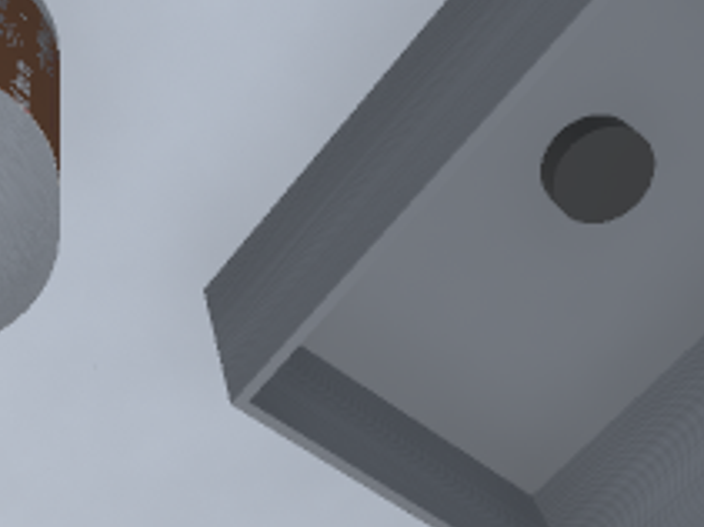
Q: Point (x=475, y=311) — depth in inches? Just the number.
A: 15.4
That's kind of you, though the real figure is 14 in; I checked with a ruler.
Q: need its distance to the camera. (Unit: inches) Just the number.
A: 14
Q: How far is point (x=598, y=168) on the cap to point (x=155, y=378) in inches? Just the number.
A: 5.5
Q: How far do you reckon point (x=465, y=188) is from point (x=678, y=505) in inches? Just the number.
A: 4.4
